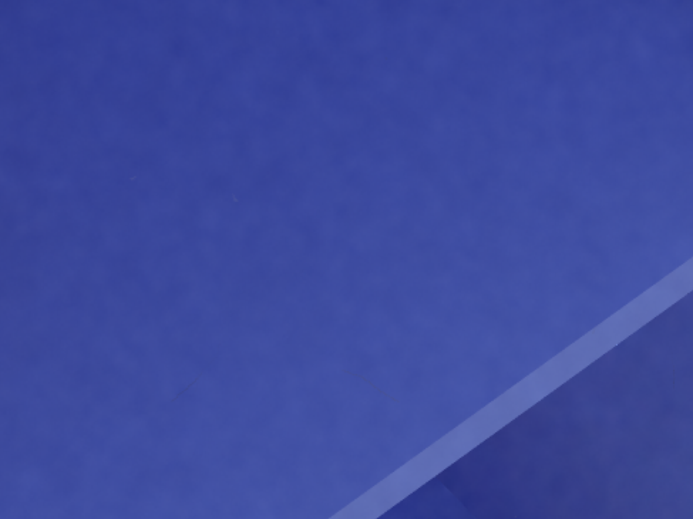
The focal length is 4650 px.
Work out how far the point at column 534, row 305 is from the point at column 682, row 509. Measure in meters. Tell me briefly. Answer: 0.229 m or so.
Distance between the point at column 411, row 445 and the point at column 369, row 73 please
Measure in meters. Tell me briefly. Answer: It's about 0.095 m.
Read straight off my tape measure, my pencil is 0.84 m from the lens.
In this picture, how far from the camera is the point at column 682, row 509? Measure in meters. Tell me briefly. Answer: Its depth is about 1.208 m.
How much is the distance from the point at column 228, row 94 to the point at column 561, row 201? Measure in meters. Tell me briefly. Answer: Estimated: 0.077 m.
